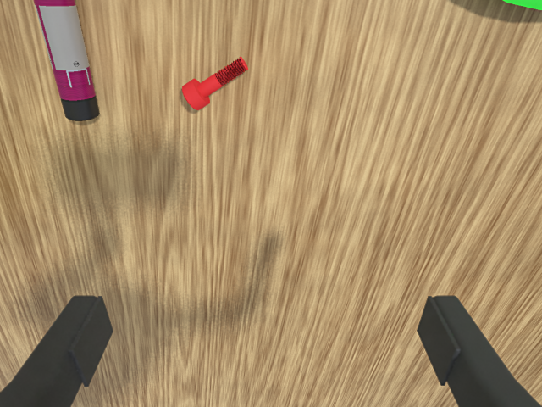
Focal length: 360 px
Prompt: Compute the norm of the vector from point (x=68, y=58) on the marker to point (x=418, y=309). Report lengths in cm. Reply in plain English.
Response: A straight line from point (x=68, y=58) on the marker to point (x=418, y=309) would be 30.4 centimetres long.

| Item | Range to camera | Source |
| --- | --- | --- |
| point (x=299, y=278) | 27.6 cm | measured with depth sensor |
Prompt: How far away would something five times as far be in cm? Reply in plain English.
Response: It works out to 138 centimetres.

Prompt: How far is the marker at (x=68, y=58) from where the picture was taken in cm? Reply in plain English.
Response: The range from the camera to the marker at (x=68, y=58) is 17.3 centimetres.

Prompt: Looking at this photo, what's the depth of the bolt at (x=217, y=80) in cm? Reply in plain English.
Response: Seen from the camera, the bolt at (x=217, y=80) lies at a depth of 18.4 centimetres.

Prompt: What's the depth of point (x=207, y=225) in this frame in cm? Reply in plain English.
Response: The distance between the lens and point (x=207, y=225) is 24.8 centimetres.

